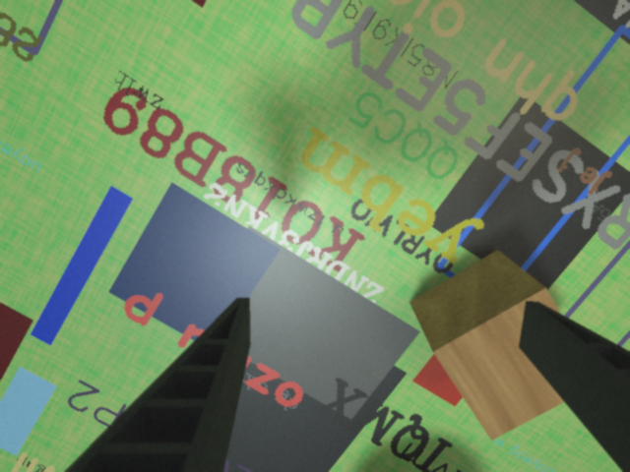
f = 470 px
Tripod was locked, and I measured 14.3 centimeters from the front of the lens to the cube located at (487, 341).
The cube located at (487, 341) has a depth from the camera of 14.3 centimeters.
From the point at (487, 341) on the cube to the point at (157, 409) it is 10.6 centimeters.
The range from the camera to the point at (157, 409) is 7 centimeters.
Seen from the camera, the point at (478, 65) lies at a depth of 15.8 centimeters.
